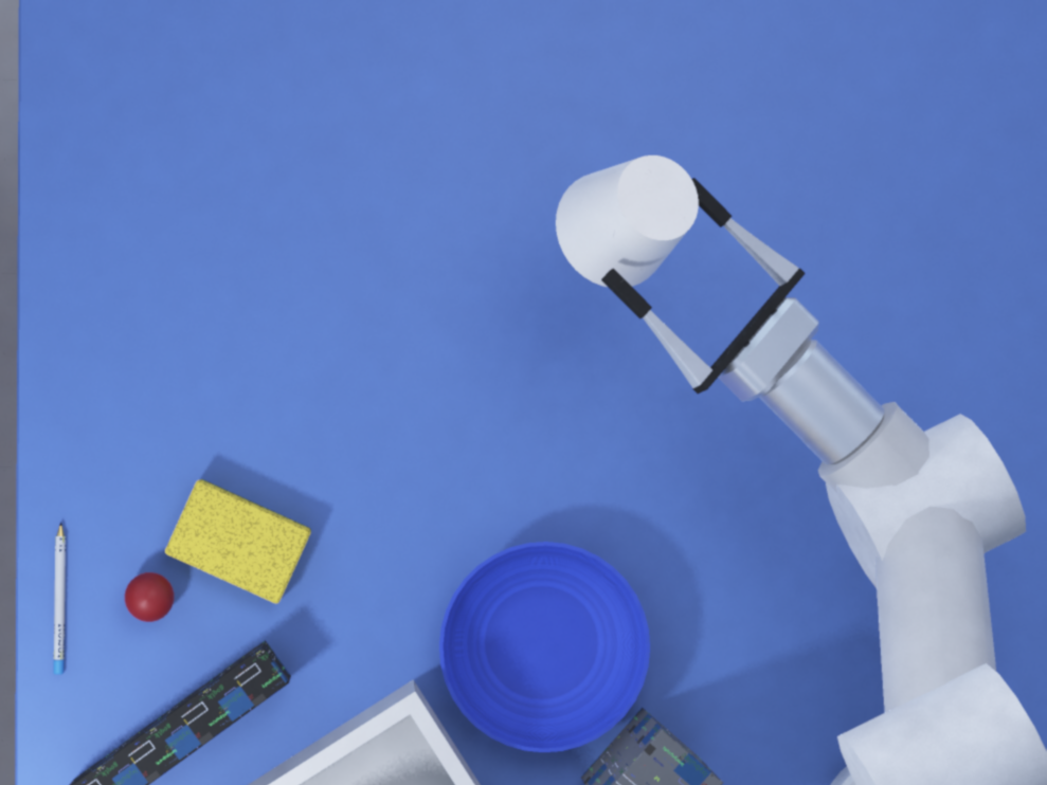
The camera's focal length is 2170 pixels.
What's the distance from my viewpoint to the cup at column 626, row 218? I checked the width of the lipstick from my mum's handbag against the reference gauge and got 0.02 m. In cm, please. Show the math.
Real size: about 10.2 cm
Endpoints: (561, 246), (697, 202)
Apparent size = sqrt((697 - 561)^2 + (246 - 202)^2) = 143 px
Depth = focal length * real size / apparent size = 2170 * 10.2 / 143 = 154.8 cm
